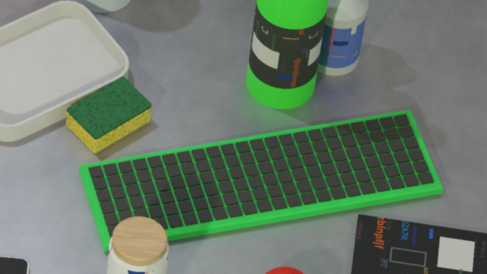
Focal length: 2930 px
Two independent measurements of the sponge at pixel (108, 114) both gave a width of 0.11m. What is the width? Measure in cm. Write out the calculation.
Physical size ≈ 11.0 cm (from the question)
No estimate is needed, so the answer is 11.0 cm.
